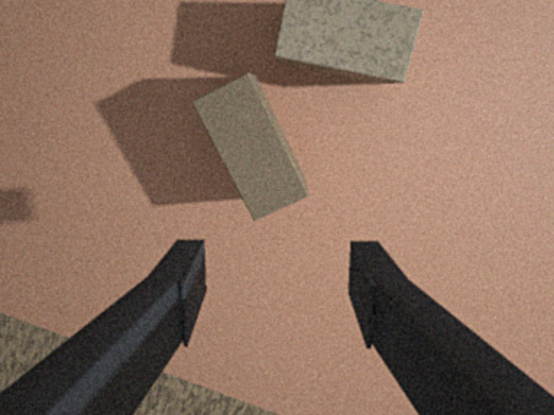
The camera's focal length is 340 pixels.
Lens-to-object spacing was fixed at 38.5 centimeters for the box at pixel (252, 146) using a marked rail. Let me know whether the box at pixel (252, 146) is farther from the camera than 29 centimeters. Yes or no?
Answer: Yes.
